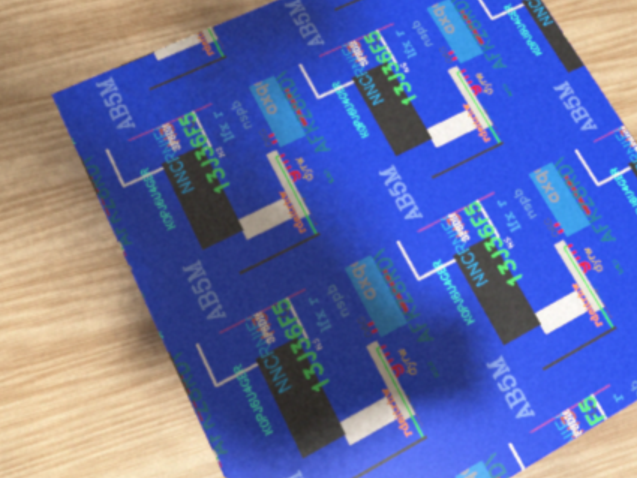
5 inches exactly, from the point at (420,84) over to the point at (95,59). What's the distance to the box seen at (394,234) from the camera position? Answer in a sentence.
It's 7.3 inches away.

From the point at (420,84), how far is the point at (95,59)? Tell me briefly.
Using the given value, 5 inches.

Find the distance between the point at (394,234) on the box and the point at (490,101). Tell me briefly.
Straight line: 2.3 inches.

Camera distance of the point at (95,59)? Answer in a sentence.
The camera is 9 inches from the point at (95,59).

